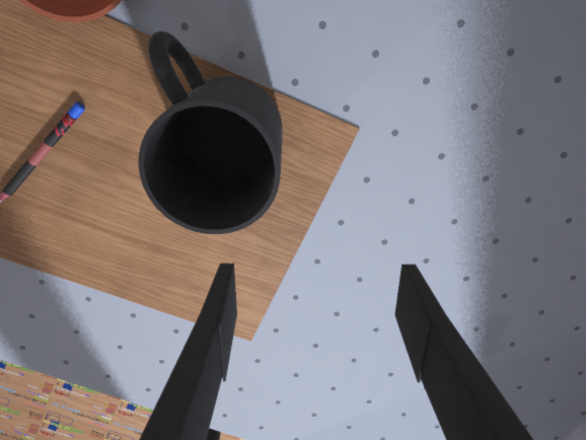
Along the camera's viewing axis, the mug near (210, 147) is 310 mm out.
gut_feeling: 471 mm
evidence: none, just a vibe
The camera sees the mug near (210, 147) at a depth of 310 mm.
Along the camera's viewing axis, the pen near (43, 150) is 306 mm out.
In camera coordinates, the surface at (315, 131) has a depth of 309 mm.
